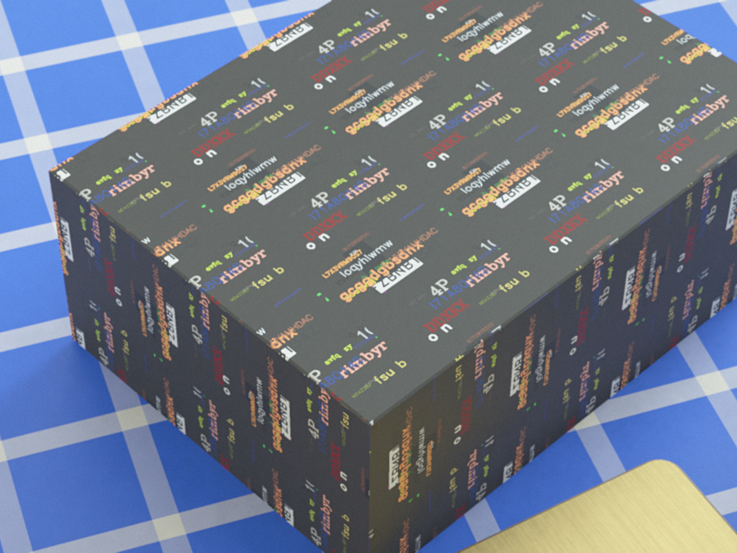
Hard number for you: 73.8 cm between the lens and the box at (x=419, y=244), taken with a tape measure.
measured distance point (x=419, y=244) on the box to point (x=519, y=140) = 6.6 cm.
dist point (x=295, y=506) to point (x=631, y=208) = 16 cm.
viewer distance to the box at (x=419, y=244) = 73.8 cm.
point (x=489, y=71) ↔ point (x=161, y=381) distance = 17.1 cm.
